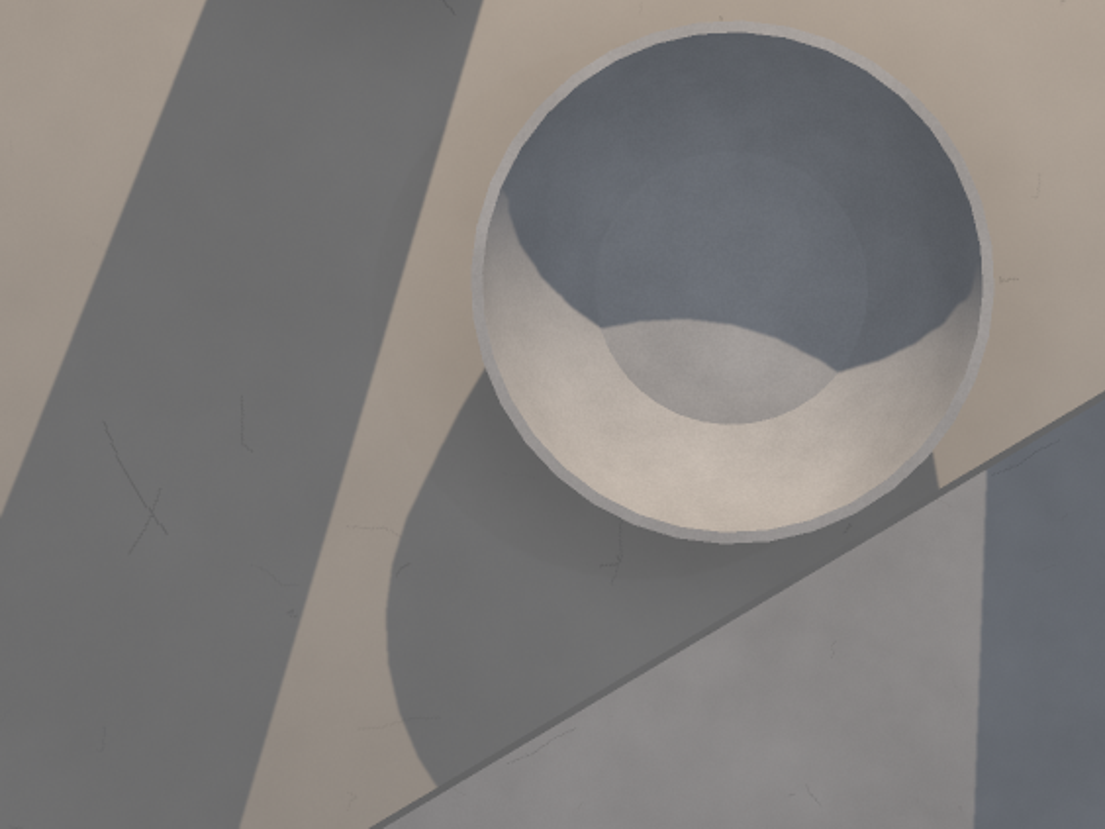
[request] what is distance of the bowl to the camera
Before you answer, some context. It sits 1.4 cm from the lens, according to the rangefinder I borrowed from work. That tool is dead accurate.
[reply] I think there's been a mix-up: it looks like 1.4 meters, not 1.4 cm.
